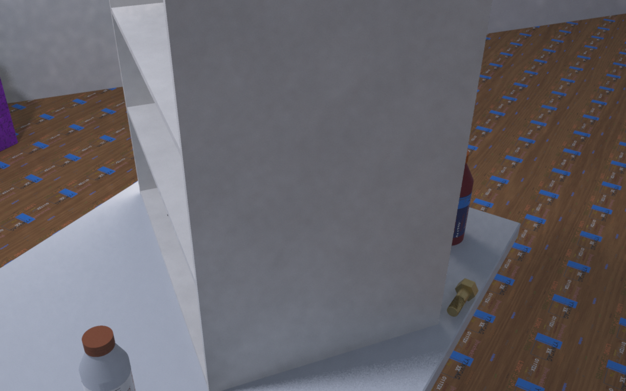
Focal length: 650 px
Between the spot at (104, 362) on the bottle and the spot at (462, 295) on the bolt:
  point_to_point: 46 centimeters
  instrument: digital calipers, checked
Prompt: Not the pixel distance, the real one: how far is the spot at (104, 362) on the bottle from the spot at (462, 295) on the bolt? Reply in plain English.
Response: Straight line: 46 centimeters.

